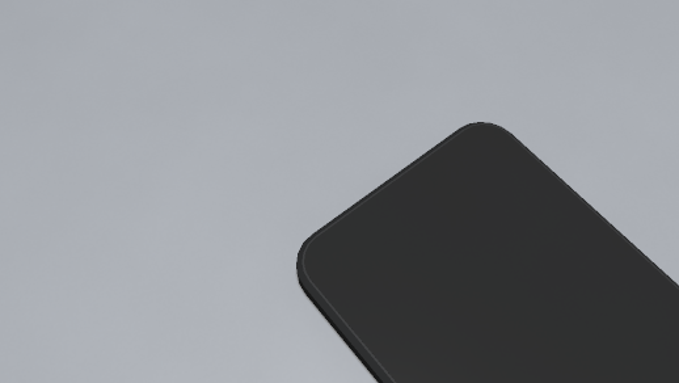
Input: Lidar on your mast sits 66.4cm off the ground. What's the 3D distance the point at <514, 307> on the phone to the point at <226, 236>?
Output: 7.5cm
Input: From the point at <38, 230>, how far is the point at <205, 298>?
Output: 5cm
